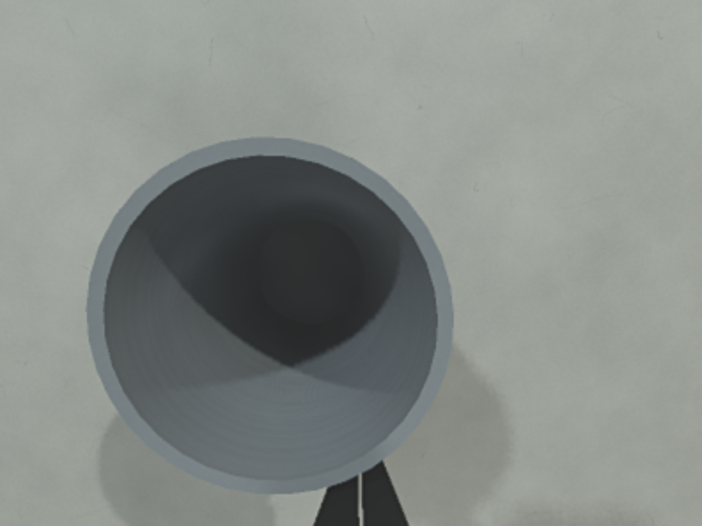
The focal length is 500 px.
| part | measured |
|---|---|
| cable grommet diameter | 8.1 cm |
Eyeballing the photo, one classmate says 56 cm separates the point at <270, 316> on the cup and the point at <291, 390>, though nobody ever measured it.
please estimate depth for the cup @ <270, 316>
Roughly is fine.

roughly 19 cm

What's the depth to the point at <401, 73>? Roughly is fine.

roughly 20 cm

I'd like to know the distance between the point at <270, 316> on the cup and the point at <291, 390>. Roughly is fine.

roughly 6 cm

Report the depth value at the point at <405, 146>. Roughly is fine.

roughly 20 cm

